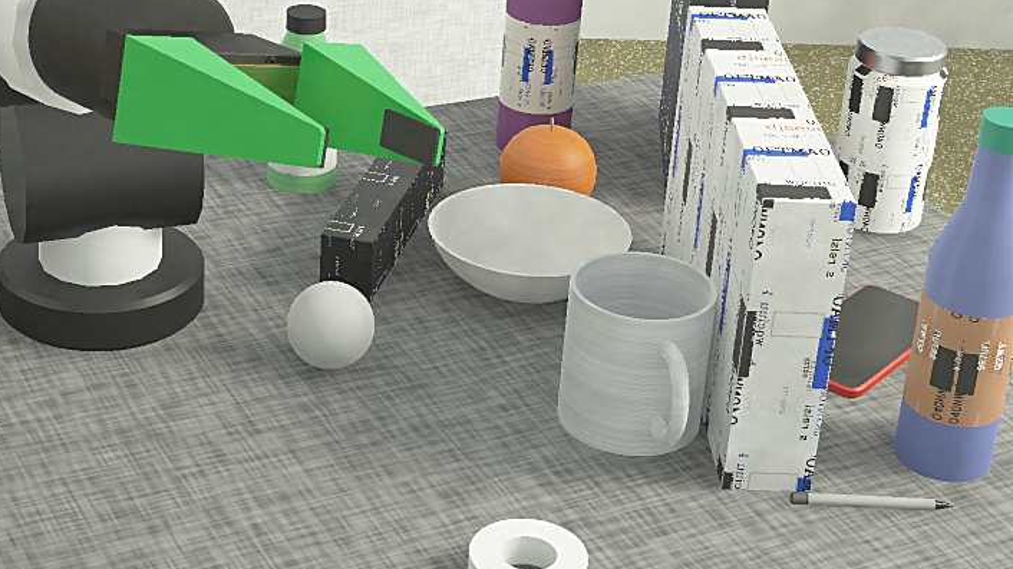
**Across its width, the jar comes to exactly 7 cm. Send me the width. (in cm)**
7 cm

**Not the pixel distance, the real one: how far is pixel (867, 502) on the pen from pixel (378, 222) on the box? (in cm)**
39 cm

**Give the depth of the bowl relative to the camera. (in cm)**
147 cm

